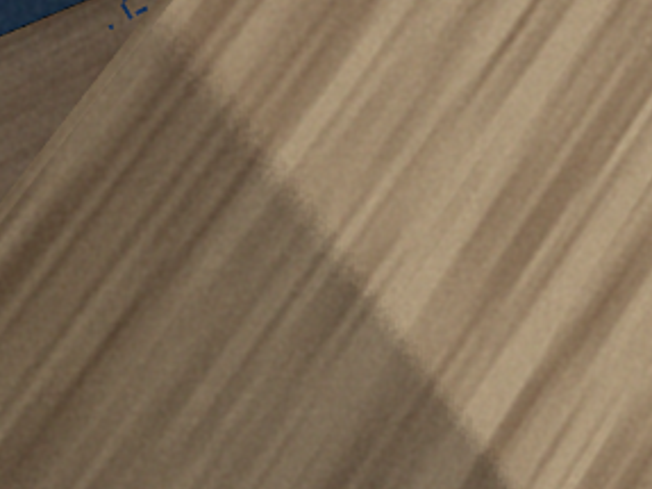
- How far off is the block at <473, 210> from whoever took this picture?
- 7.4 cm
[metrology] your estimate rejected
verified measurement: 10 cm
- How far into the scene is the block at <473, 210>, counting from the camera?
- 10 cm
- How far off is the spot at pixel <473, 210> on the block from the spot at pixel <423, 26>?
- 1.8 cm
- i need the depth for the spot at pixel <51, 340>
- 8.9 cm
